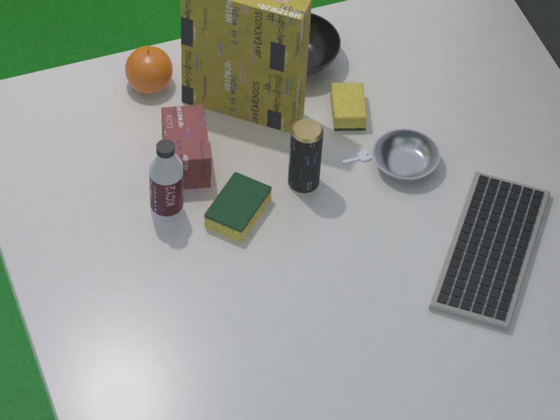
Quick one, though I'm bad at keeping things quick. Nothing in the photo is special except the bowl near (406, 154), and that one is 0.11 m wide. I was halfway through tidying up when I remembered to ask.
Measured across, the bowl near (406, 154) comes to 0.11 m.
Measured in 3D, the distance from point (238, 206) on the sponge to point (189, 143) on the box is 0.13 m.
